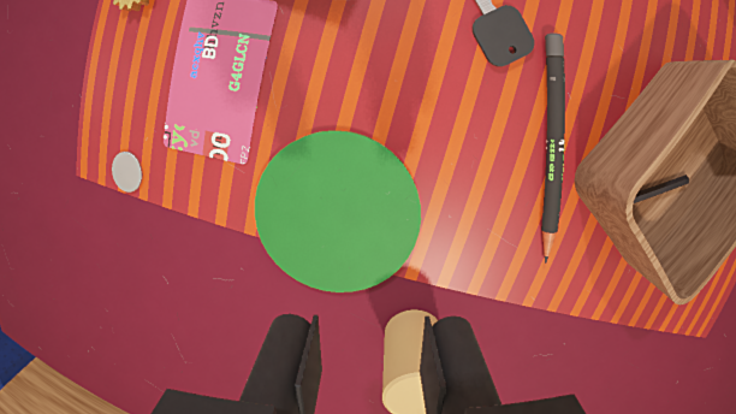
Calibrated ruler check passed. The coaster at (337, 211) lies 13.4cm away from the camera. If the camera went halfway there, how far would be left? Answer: That would be 6.7cm.
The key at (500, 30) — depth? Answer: 11.2cm from the camera.
